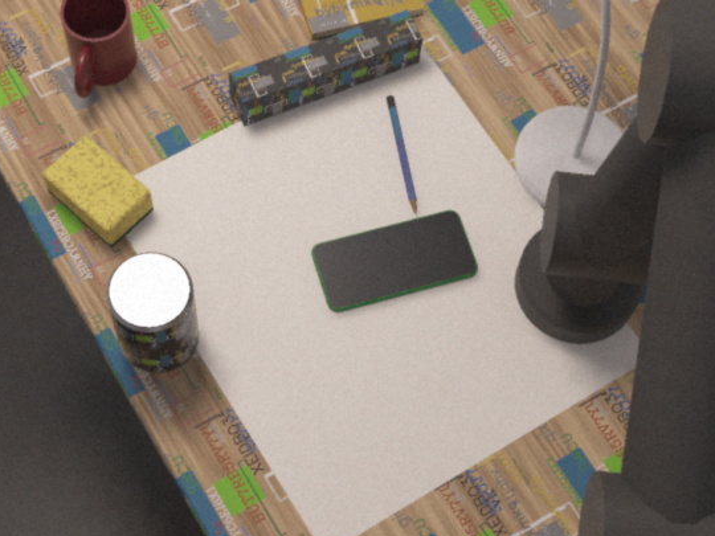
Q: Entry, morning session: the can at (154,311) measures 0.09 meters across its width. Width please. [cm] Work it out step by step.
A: Actual size = 9.0 cm (as stated)
So the width is 9.0 cm.
